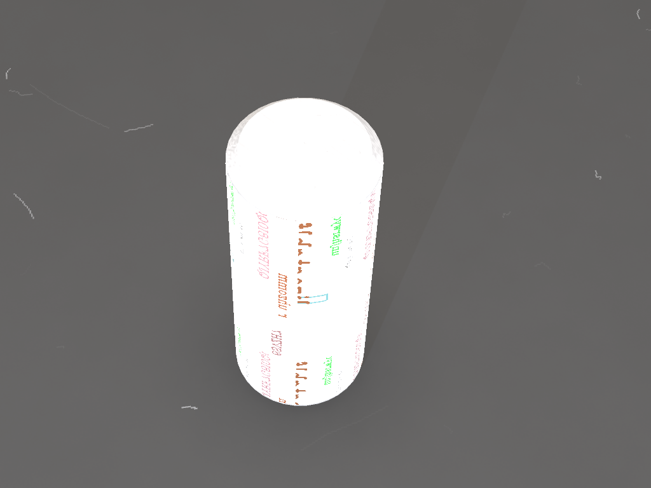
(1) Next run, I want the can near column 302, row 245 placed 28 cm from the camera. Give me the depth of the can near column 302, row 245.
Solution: 42.3 cm.
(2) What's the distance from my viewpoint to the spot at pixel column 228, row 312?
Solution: 54.3 cm.
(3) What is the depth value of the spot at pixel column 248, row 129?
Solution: 42.8 cm.
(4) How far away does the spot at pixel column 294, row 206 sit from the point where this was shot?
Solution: 41.1 cm.
